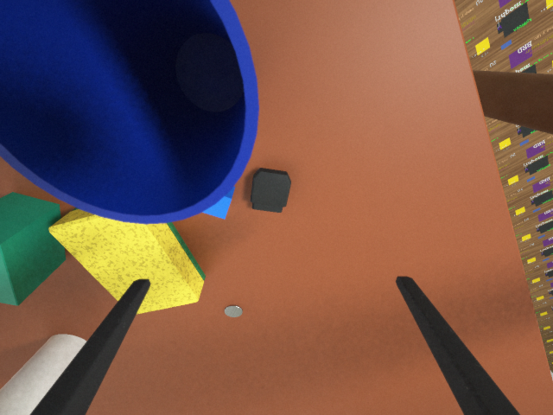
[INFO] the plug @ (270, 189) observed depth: 6.9 inches
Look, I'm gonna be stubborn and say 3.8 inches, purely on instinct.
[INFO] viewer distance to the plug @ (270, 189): 6.9 inches
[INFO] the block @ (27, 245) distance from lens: 6.7 inches
